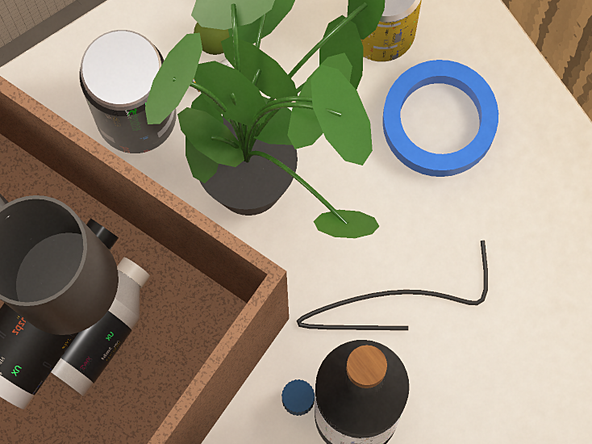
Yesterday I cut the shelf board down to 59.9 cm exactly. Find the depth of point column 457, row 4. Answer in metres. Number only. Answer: 1.73
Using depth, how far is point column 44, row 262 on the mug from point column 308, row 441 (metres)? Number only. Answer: 0.3
